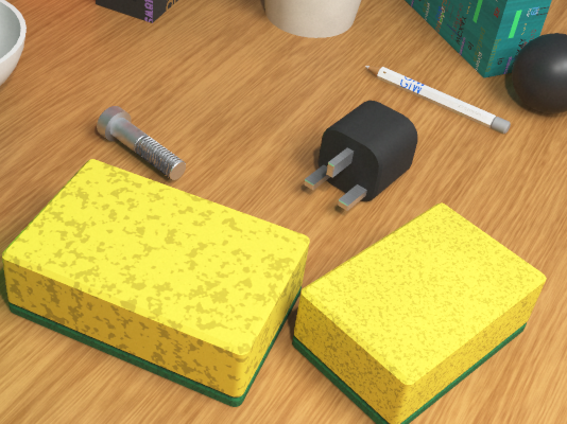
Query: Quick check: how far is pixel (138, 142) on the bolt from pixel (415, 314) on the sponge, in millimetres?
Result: 183
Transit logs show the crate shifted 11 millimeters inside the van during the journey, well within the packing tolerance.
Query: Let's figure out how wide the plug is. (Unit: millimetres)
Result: 47
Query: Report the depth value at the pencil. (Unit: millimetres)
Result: 541
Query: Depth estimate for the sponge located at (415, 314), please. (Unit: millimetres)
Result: 369
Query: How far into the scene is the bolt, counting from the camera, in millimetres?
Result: 481
